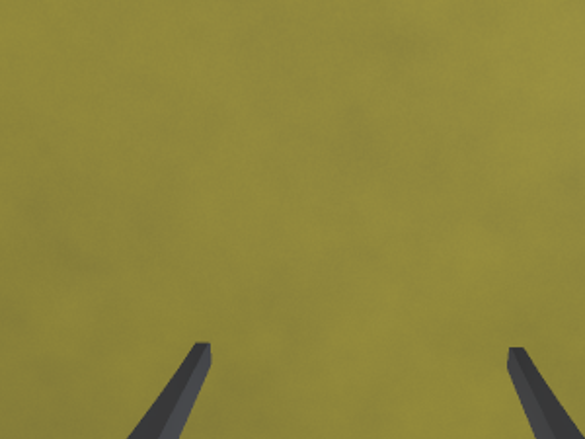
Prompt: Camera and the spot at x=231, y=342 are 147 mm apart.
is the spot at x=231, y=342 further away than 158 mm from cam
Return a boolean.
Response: False

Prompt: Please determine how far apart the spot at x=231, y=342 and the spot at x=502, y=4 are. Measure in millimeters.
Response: 112 mm

